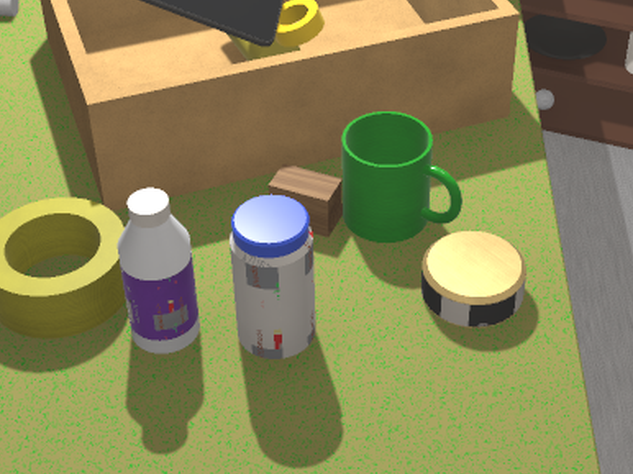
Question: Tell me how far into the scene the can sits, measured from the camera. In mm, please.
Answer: 980 mm

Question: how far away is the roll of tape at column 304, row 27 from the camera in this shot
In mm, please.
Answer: 1163 mm

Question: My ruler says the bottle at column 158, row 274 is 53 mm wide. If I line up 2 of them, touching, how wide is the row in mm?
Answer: 106 mm

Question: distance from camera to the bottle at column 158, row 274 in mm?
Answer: 902 mm

